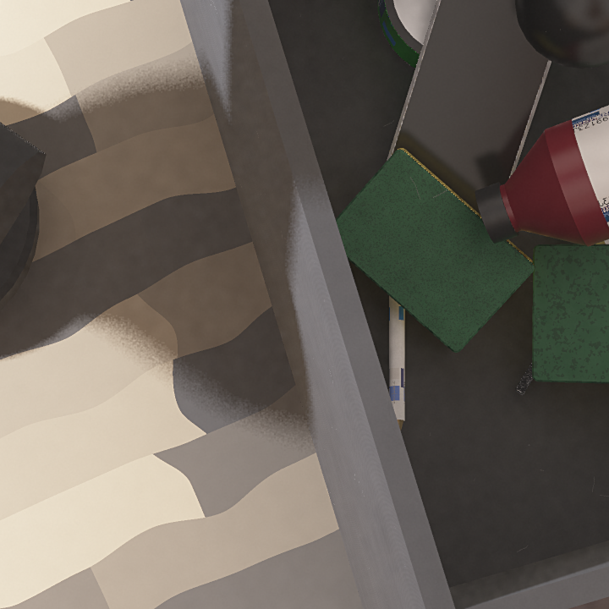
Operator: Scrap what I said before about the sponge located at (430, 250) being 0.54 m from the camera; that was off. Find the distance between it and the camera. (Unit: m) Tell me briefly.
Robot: Around 1.029 m.
